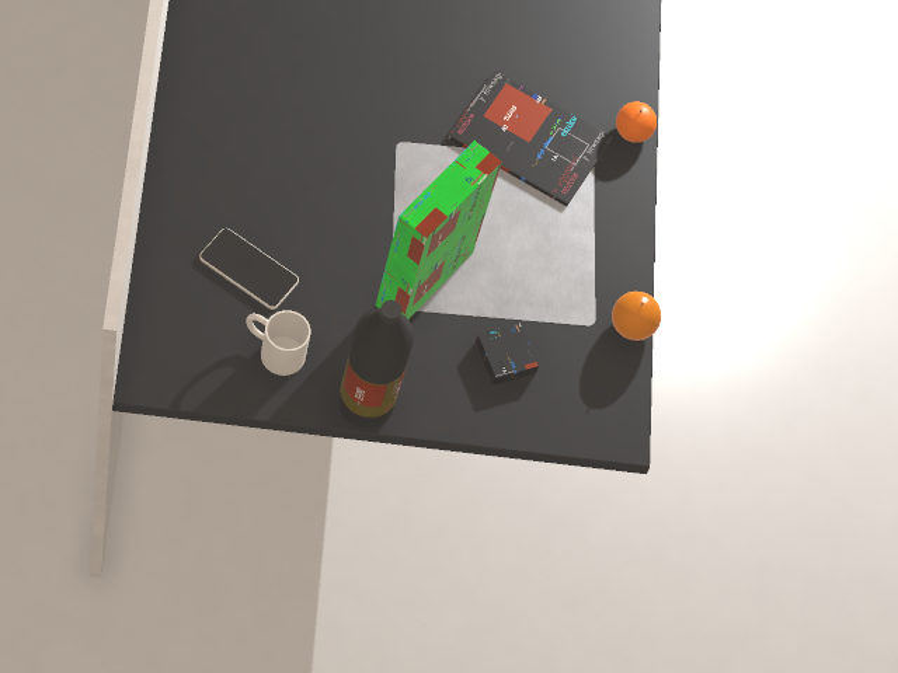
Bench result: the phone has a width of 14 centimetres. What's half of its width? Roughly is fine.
7 centimetres

